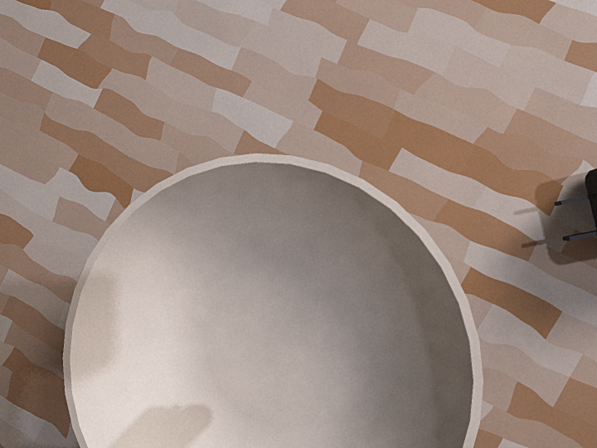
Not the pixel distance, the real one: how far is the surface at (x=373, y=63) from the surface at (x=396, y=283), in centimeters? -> 9cm
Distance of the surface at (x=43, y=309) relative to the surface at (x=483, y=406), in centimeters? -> 19.6cm
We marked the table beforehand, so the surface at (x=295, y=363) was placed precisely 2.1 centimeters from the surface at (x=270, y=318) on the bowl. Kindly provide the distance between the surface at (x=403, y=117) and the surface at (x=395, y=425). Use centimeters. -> 12.1cm
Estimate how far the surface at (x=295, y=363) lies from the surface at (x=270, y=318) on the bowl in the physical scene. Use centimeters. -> 2.1cm
